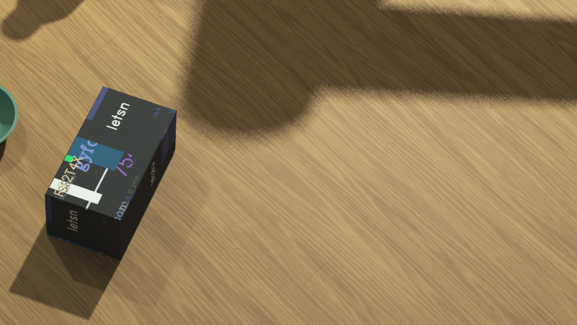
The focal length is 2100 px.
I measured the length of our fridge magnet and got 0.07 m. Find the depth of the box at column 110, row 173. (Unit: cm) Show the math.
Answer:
Actual size ~ 14.4 cm
Edges: (74, 243), (145, 101)
Apparent size = sqrt((145 - 74)**2 + (243 - 101)**2) = 159 px
Distance = focal length * actual size / apparent size = 2100 * 14.4 / 159 = 190.2 cm
